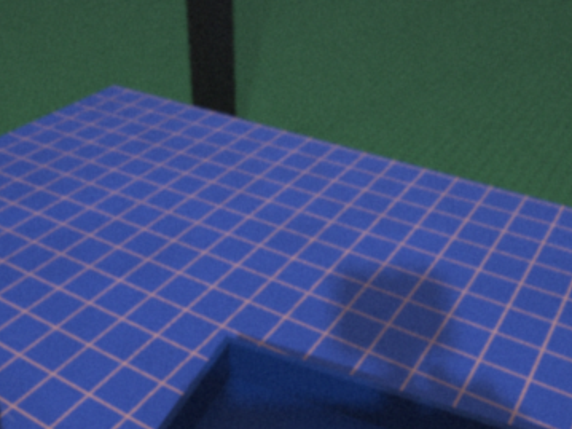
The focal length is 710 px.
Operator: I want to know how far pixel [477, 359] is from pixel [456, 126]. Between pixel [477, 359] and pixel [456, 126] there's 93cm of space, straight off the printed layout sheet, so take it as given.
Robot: 93cm
